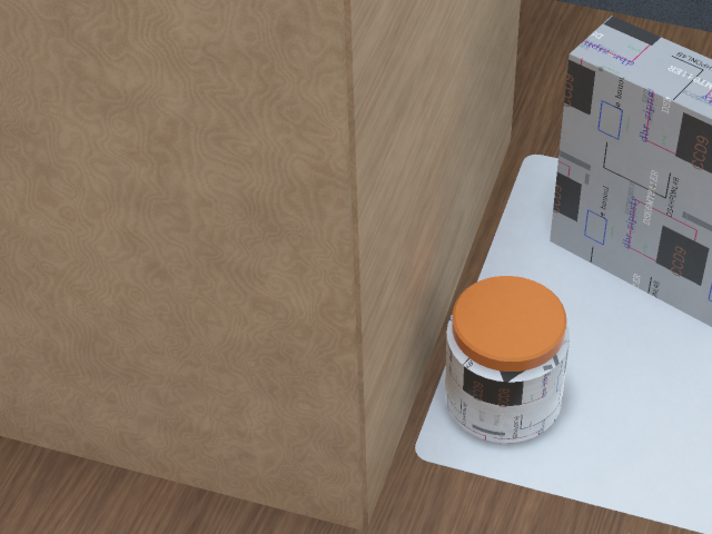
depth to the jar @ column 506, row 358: 101.3 cm
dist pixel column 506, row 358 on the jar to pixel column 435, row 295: 11 cm
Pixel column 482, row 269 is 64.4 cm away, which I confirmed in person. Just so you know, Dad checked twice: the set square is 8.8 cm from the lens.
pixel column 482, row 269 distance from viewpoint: 64.4 cm
